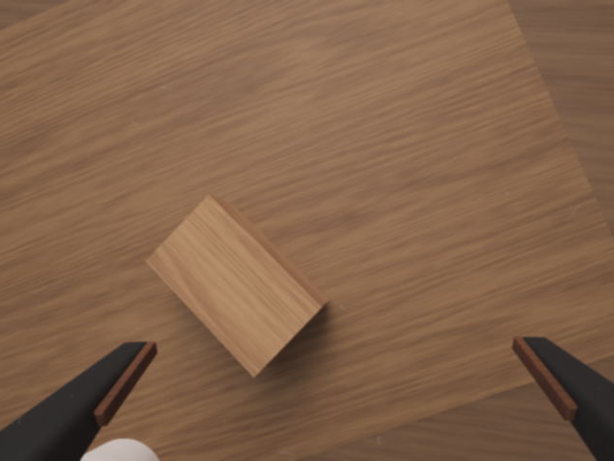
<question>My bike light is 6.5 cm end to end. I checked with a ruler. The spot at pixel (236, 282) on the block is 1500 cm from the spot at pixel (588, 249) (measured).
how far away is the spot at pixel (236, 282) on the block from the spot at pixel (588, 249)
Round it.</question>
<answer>1500 cm can't be right. It looks like about 20 cm.</answer>
